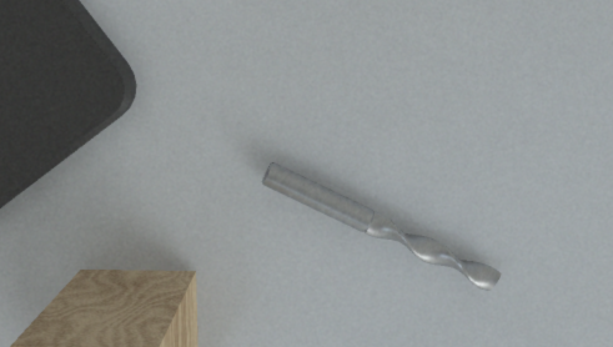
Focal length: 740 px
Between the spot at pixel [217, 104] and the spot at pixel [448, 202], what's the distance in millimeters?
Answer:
~72 millimeters
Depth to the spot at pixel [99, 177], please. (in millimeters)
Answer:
Roughly 214 millimeters.
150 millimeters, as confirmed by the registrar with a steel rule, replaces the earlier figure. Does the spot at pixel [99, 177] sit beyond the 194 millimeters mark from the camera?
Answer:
No
